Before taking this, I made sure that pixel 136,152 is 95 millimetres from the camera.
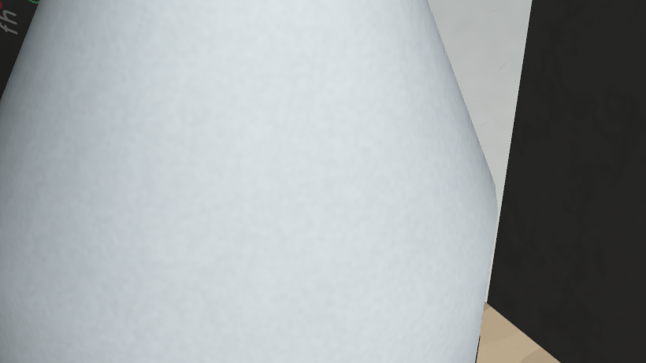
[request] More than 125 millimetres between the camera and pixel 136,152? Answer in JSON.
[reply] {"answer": false}
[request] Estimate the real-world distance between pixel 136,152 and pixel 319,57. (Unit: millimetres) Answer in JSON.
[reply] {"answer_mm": 14}
